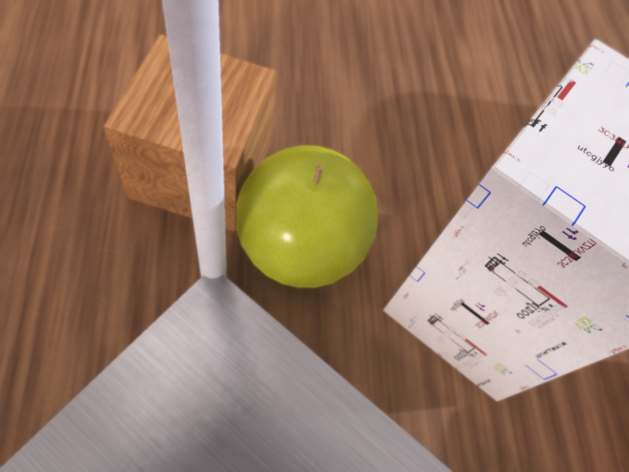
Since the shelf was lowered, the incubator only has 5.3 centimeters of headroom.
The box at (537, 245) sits 15.6 centimeters from the camera.
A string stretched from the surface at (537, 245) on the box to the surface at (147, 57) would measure 17.8 centimeters.
